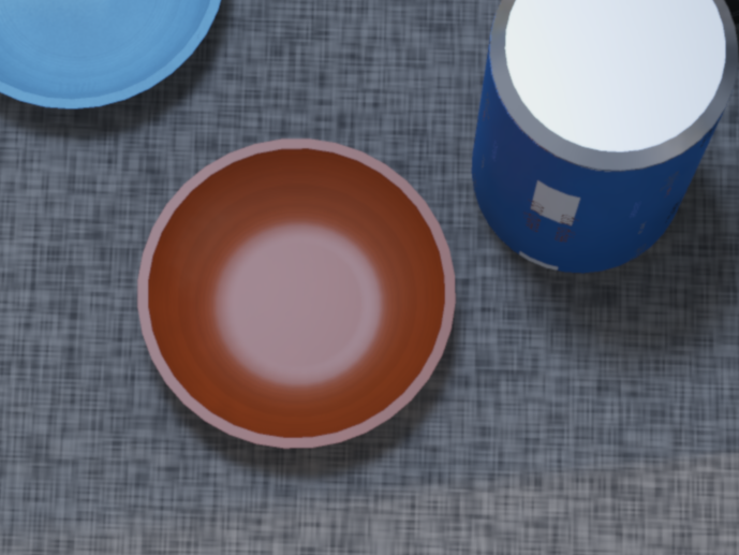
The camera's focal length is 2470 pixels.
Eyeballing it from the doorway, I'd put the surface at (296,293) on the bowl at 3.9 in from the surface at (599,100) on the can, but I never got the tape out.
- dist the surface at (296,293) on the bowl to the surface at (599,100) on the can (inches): 5.7
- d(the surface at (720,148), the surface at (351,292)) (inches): 4.9
